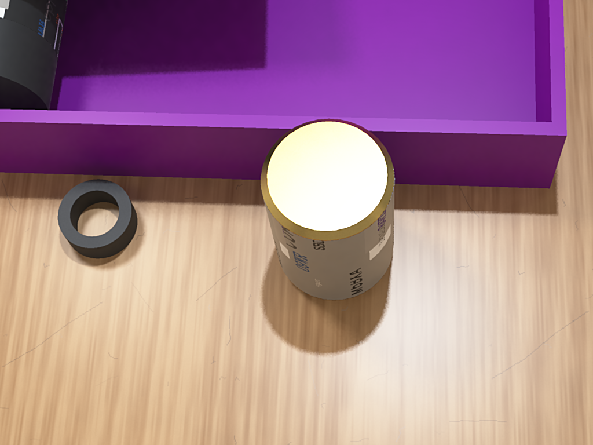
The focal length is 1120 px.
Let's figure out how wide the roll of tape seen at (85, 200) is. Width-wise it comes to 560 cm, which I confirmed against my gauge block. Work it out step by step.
560 cm can't be right, so I'll go by the picture.
Distance from the camera ≈ 71.8 cm
Edge pixels: (65, 238), (130, 199)
Apparent size = √((130 - 65)² + (238 - 199)²) = 76 px
Physical size = distance from the camera · apparent size / focal length = 71.8 · 76 / 1120 = 4.9 cm
